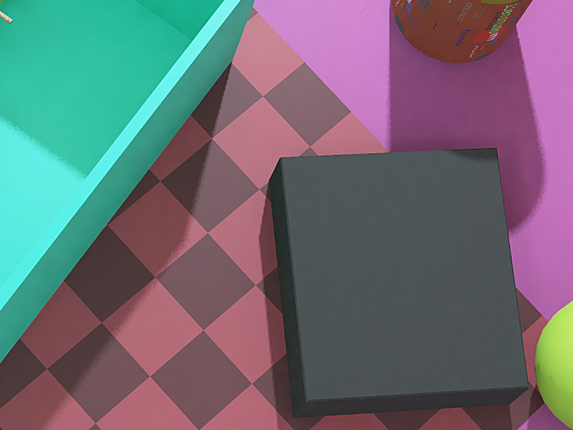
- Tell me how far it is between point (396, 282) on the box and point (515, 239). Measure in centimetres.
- Somewhere around 8.8 cm.
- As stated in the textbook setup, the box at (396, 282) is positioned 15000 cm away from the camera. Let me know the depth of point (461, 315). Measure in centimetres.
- 103.6 cm or so.
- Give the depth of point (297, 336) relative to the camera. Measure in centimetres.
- About 102.4 cm.
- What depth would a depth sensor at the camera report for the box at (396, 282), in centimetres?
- 15000 cm can't be right. It looks like about 103.6 cm.
